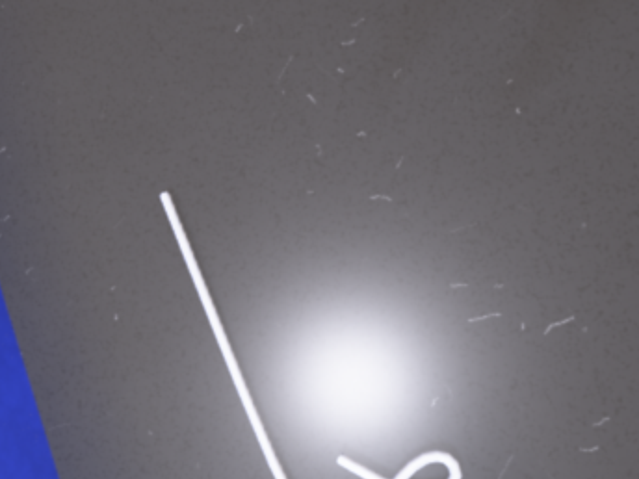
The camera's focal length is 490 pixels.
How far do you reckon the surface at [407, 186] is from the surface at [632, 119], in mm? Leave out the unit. 123
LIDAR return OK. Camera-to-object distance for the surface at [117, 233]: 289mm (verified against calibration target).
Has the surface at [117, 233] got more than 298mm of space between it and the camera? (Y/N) N
